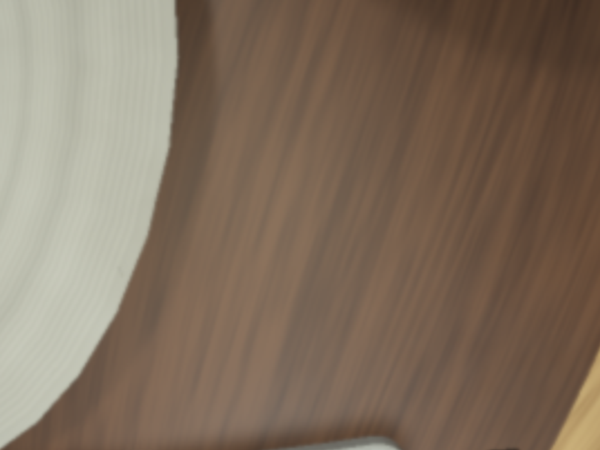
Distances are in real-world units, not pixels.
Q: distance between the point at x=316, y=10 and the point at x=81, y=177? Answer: Around 3 inches.
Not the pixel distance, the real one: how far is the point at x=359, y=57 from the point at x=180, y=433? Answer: Around 4.9 inches.
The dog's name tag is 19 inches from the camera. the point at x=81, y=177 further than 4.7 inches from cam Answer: Yes.
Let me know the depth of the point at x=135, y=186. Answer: Around 5.5 inches.
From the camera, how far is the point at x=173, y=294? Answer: Around 6.4 inches.
